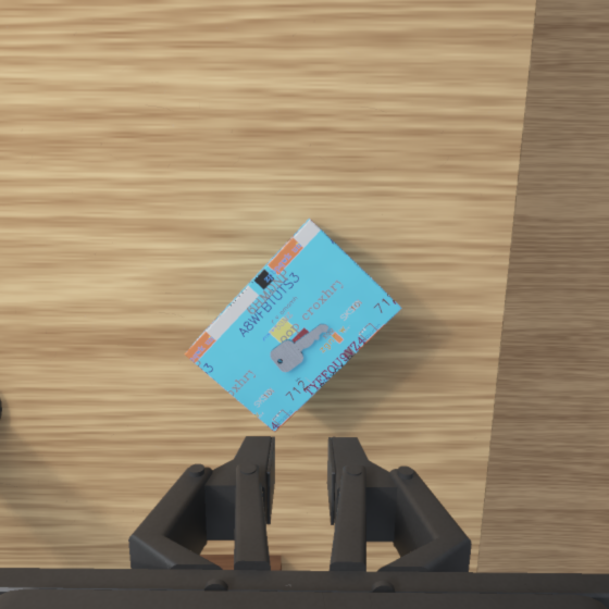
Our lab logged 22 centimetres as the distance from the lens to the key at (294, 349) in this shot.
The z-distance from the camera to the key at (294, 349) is 22 centimetres.
